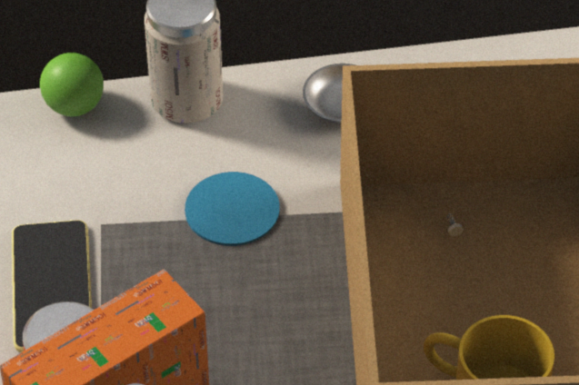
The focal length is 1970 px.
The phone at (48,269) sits 1.93 m from the camera.
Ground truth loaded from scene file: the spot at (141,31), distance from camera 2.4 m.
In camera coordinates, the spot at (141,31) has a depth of 2.4 m.
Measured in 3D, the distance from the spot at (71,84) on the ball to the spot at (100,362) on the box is 0.5 m.
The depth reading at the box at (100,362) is 1.61 m.
